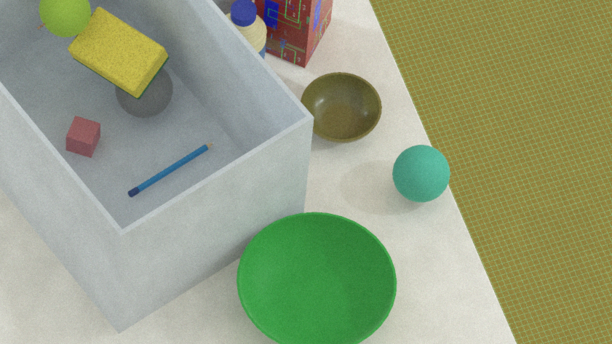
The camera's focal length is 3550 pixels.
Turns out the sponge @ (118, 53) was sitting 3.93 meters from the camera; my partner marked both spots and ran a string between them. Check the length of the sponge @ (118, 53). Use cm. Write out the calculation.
Distance = 393.0 cm (from the question)
Edge pixels: (83, 30), (155, 76)
Apparent size = √((155 - 83)² + (76 - 30)²) = 85 px
True size = distance × apparent size / focal length = 393.0 × 85 / 3550 = 9.4 cm
